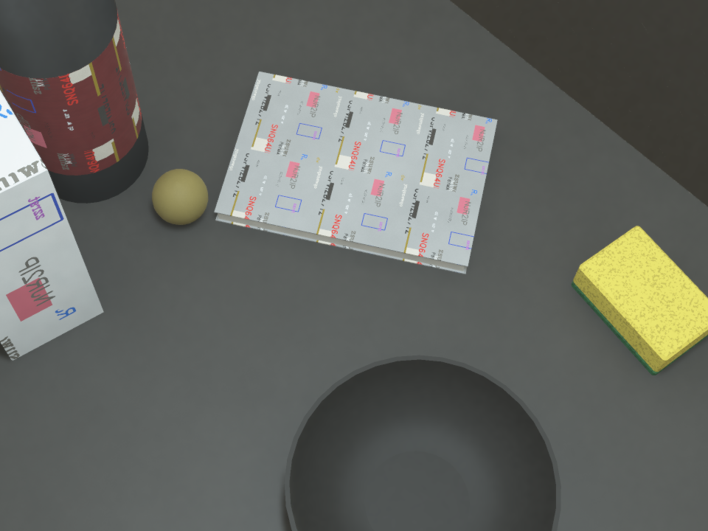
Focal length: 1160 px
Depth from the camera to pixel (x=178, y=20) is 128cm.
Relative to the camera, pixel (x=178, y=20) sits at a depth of 128cm.
